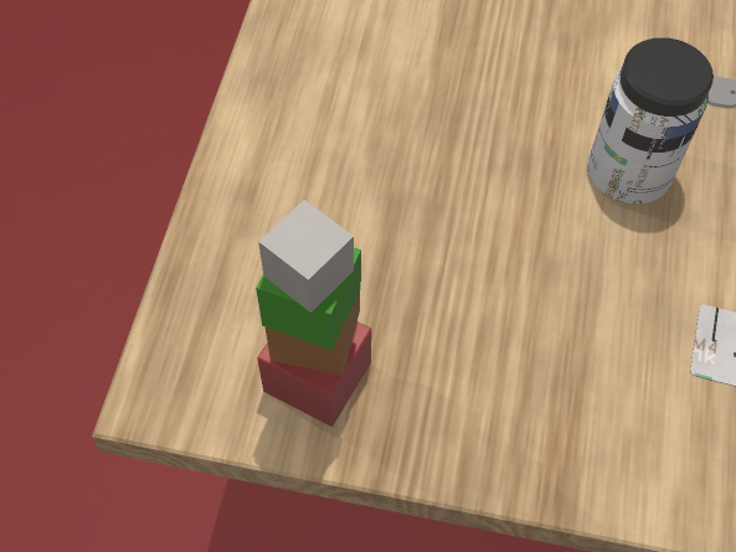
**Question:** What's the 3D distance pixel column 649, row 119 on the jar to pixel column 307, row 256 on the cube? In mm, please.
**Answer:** 267 mm

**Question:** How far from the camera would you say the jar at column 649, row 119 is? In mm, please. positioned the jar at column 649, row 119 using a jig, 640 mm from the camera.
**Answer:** 640 mm

